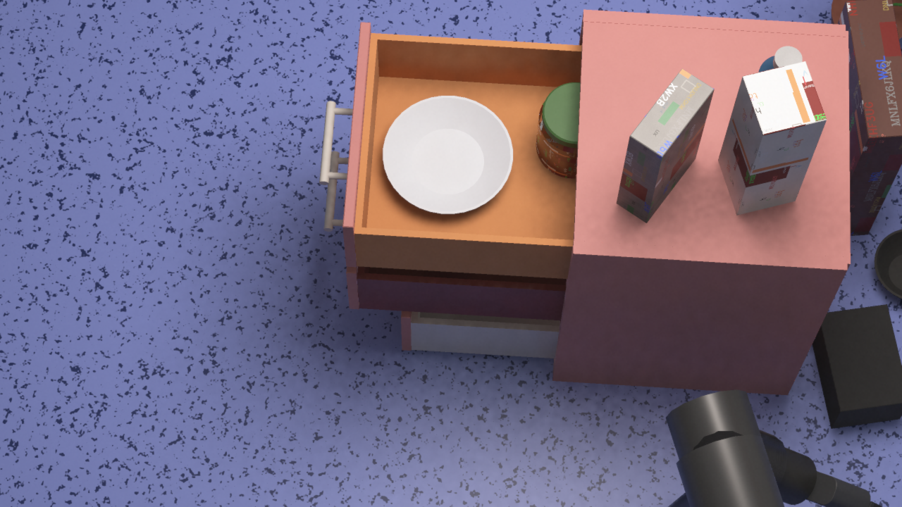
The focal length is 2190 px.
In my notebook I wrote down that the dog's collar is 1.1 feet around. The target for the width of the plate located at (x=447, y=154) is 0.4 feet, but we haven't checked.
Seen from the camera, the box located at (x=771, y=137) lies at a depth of 7.4 feet.
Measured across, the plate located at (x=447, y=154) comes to 0.5 feet.
